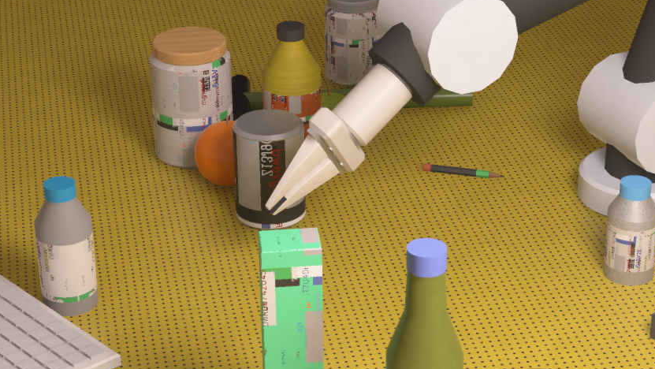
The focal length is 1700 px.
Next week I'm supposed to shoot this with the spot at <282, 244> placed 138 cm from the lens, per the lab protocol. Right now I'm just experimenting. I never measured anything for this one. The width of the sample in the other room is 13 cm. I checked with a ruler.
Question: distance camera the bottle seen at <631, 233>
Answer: 164 cm.

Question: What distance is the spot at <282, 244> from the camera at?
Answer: 134 cm.

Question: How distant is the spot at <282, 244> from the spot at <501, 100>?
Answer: 79 cm.

